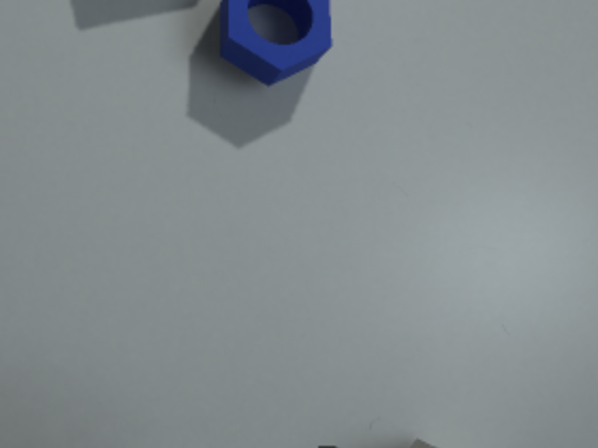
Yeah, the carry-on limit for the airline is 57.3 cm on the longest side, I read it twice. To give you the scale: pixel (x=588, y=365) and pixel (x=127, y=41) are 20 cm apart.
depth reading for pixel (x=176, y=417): 19.1 cm
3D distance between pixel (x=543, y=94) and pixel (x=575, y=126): 1.8 cm
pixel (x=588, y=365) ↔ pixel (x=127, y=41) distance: 20 cm
